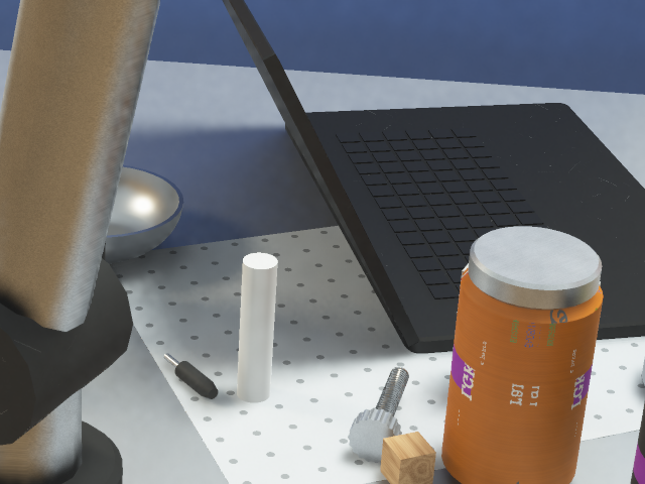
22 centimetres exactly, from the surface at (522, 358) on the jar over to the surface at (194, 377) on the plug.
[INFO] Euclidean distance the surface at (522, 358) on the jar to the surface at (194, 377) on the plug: 22 centimetres.
